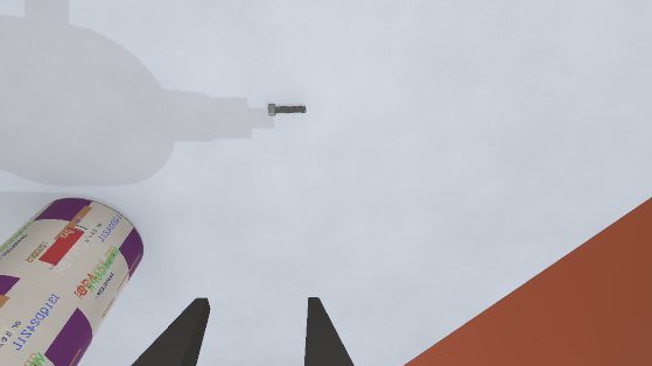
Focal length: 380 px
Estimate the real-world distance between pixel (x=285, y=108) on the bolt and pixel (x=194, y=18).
59 millimetres
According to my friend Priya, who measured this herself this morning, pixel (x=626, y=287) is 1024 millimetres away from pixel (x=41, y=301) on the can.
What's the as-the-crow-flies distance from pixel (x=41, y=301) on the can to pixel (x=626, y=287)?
1024 millimetres
